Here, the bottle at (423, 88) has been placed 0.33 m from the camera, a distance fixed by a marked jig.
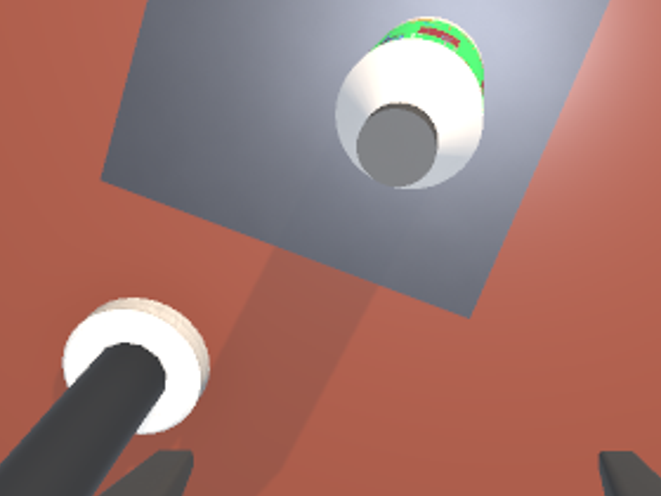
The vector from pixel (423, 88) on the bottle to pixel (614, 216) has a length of 0.211 m.
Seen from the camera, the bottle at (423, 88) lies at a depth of 0.33 m.
